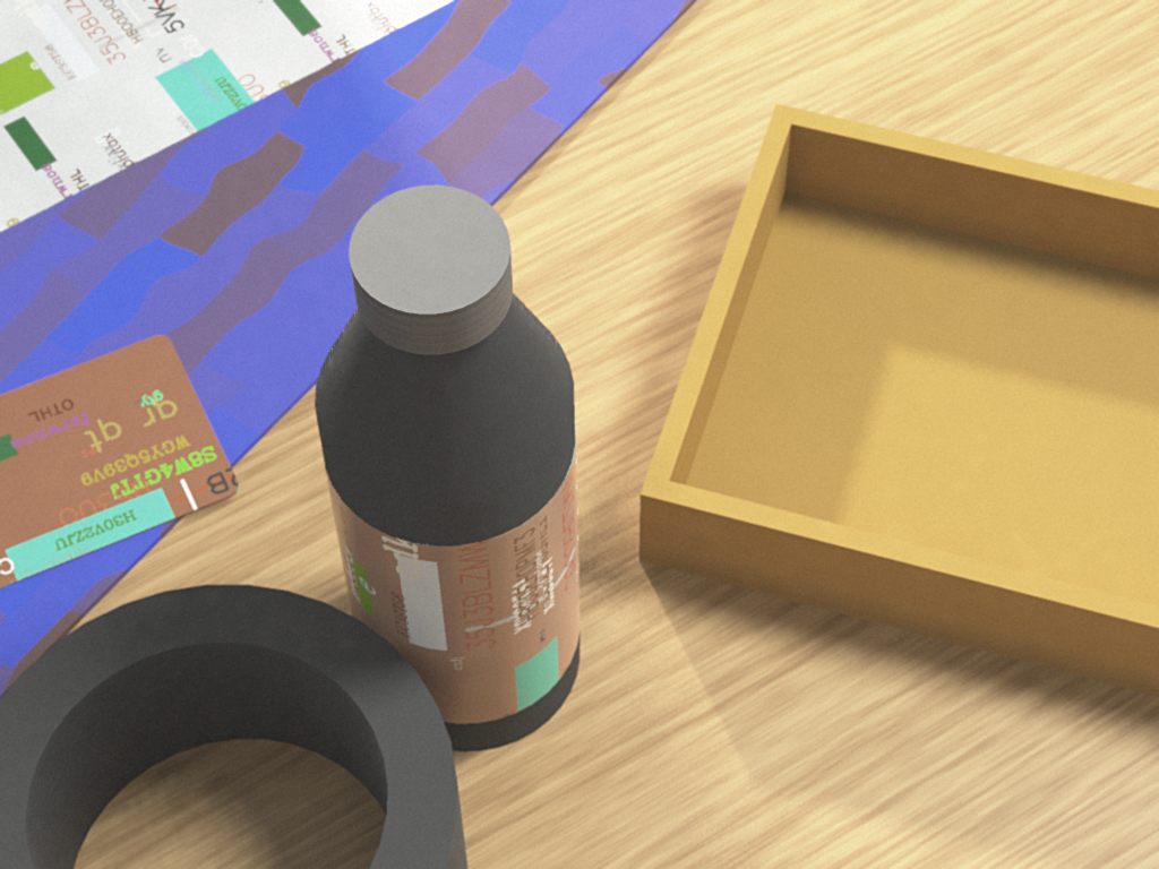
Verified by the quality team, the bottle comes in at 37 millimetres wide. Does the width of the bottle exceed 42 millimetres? no
